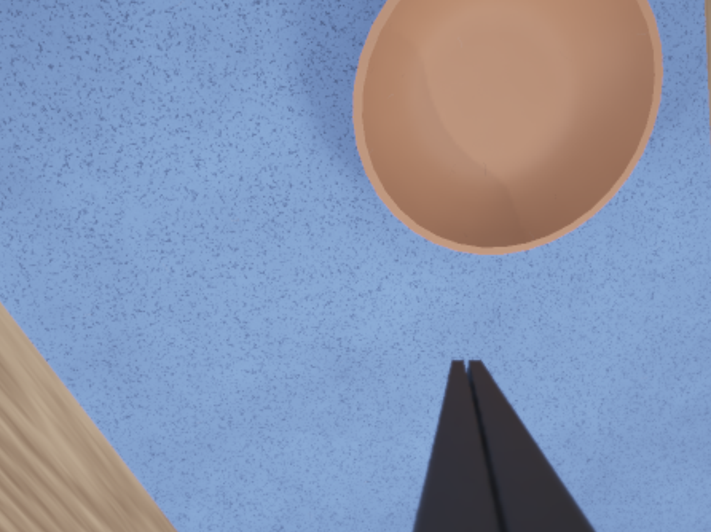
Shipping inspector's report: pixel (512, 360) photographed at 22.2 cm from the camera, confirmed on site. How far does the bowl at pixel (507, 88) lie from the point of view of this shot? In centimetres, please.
17.1

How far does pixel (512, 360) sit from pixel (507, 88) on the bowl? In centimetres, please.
10.6

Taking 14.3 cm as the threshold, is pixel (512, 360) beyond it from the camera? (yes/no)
Yes.

